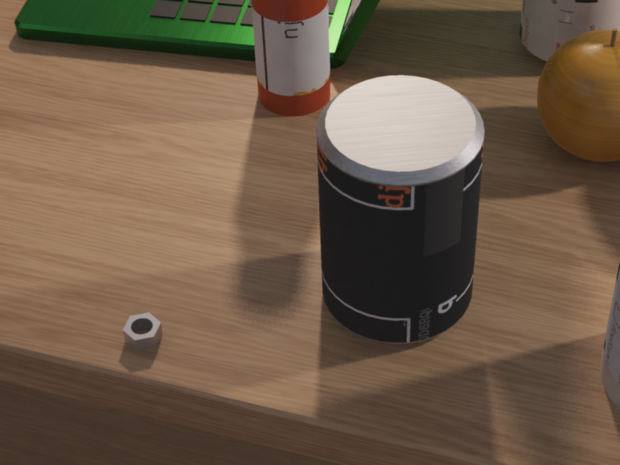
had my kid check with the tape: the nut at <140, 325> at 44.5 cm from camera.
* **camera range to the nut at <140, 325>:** 44.5 cm
